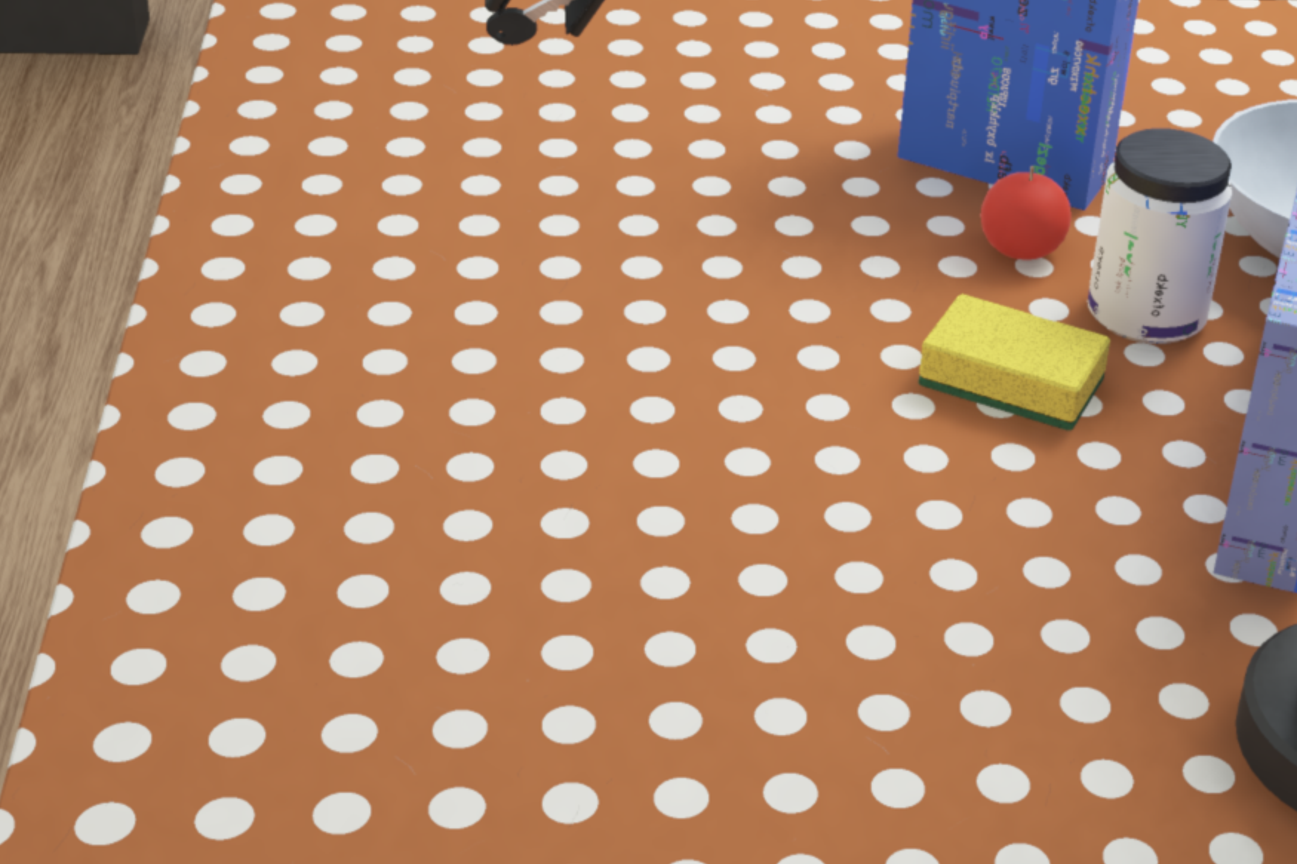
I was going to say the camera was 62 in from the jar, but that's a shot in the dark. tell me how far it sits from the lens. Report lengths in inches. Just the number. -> 54.6
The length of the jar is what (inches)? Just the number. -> 5.4
